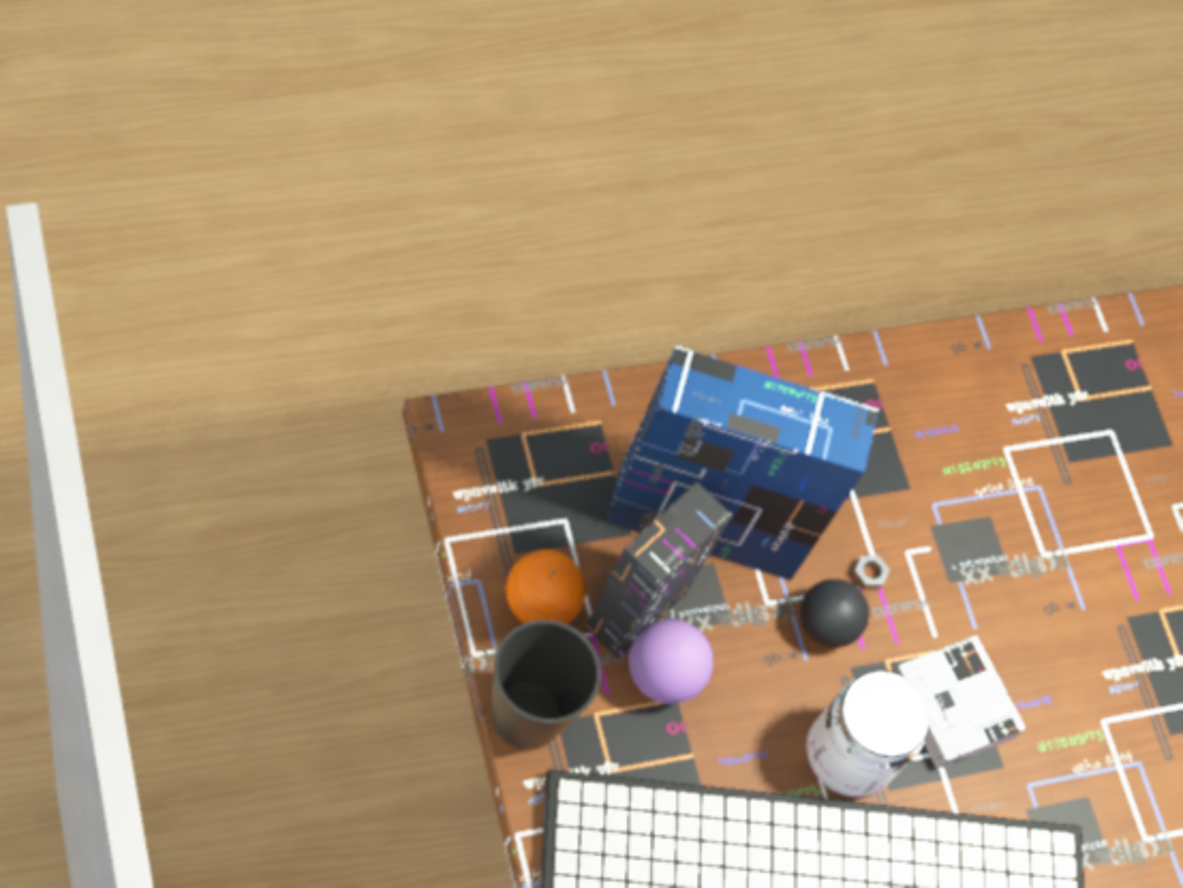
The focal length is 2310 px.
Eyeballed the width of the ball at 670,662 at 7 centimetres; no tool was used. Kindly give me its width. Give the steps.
Depth ~ 182.0 cm
Edges: (634, 642), (706, 679)
Size in pixels = sqrt((706 - 634)**2 + (679 - 642)**2) = 81 px
True size = depth * size in pixels / focal length = 182.0 * 81 / 2310 = 6.4 cm
